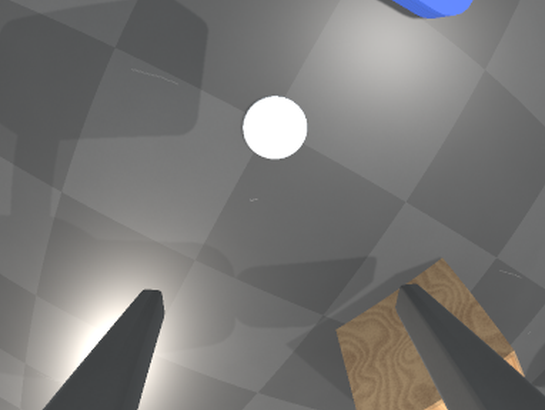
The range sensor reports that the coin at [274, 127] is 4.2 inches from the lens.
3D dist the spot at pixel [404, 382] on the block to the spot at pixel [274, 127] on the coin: 3.4 inches
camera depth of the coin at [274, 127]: 4.2 inches
